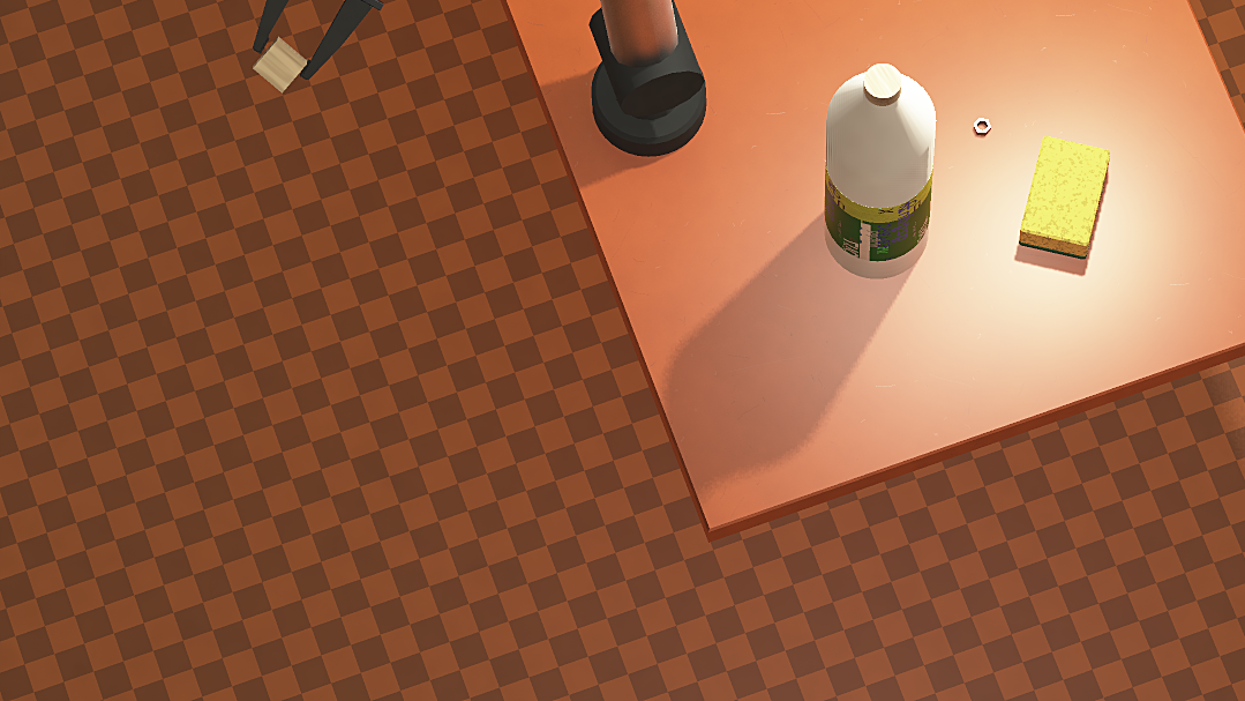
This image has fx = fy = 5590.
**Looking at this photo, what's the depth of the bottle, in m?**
4.47 metres

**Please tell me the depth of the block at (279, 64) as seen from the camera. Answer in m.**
4.39 metres

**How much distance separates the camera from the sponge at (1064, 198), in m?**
4.67 metres

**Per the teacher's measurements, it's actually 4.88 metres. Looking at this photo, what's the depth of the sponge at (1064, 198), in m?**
4.88 metres

